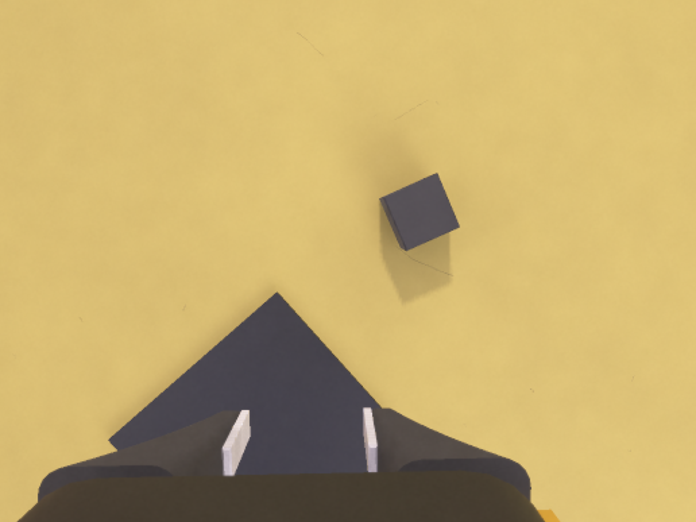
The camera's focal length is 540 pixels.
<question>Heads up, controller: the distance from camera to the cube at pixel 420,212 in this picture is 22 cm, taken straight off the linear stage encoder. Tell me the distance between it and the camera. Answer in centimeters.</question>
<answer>22 cm.</answer>
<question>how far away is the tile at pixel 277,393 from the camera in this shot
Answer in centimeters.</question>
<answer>Depth: 24.8 cm.</answer>
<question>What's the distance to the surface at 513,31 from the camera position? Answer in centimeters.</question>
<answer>That's 23.8 cm.</answer>
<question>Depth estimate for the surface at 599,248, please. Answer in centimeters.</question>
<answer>Depth: 24.6 cm.</answer>
